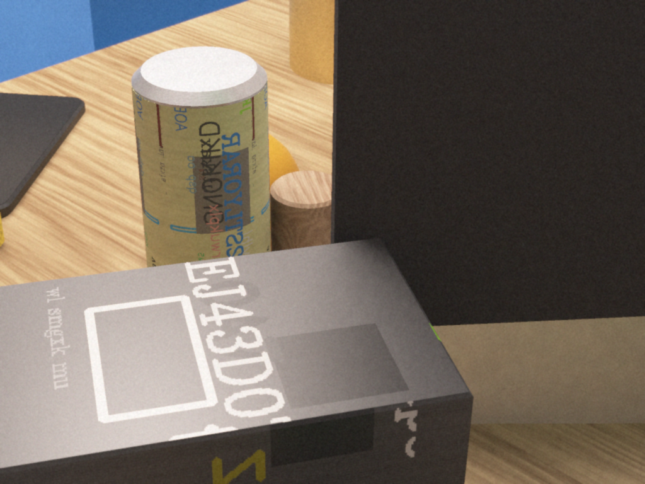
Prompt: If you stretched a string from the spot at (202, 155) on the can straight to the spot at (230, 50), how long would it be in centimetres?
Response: Approximately 5.2 cm.

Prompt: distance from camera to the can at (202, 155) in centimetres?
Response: Approximately 41.9 cm.

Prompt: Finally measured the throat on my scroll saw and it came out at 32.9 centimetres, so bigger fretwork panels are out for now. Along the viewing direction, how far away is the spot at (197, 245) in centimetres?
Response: Approximately 44 cm.

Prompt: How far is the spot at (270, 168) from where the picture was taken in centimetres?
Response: Approximately 51.8 cm.

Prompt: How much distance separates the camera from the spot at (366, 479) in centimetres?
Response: Approximately 22.4 cm.

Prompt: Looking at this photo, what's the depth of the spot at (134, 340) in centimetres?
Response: Approximately 23.3 cm.

